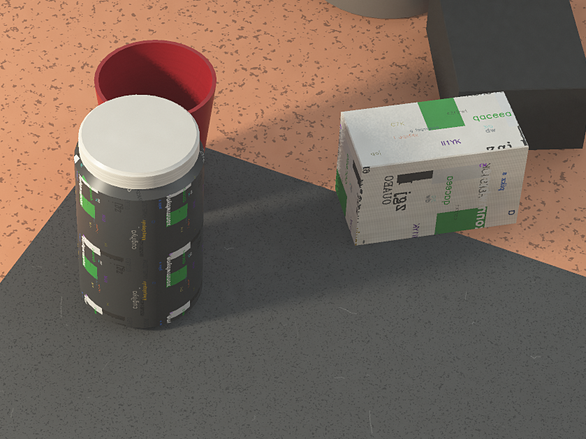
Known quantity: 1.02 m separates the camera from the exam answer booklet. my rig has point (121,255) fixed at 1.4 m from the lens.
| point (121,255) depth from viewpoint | 1.4 m |
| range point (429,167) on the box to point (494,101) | 0.08 m |
